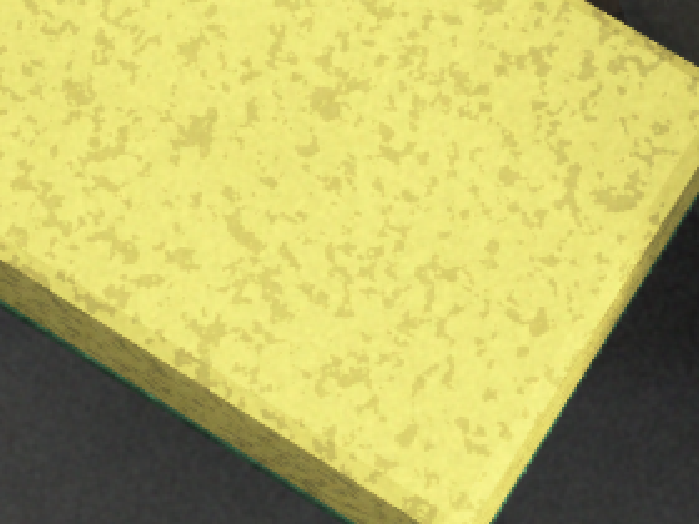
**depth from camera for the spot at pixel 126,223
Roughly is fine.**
~38cm

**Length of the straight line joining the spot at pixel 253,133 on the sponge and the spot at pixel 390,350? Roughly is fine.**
~3cm

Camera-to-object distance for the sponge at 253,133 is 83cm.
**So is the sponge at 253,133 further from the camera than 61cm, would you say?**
yep

